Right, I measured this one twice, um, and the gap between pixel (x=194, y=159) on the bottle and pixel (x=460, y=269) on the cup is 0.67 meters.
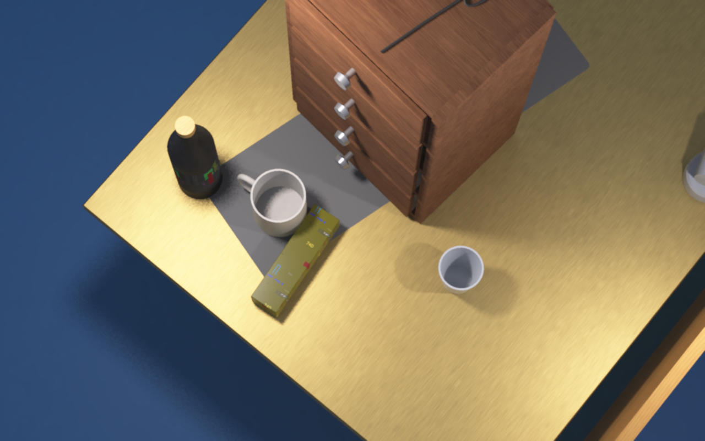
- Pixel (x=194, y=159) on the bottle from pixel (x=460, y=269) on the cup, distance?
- 0.67 meters
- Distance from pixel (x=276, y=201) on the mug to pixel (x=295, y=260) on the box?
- 0.16 meters
